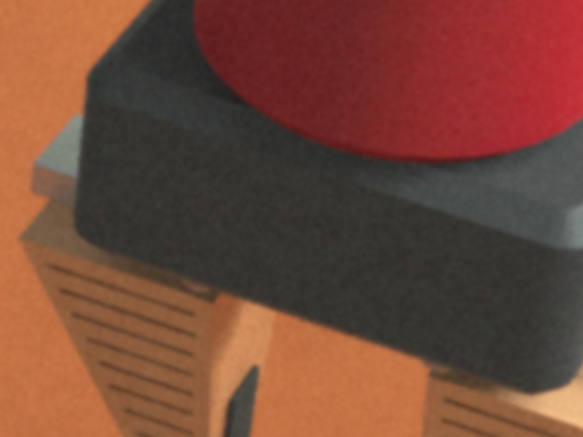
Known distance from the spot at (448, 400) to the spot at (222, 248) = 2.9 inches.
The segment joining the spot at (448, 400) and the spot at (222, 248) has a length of 2.9 inches.
